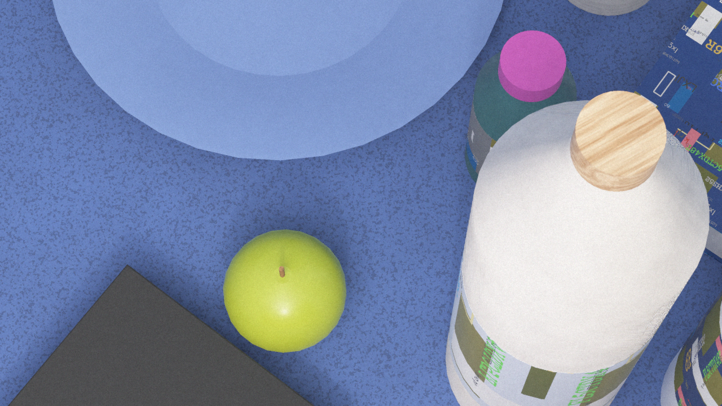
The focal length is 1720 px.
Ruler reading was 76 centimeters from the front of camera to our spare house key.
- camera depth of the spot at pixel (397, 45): 90.5 centimeters.
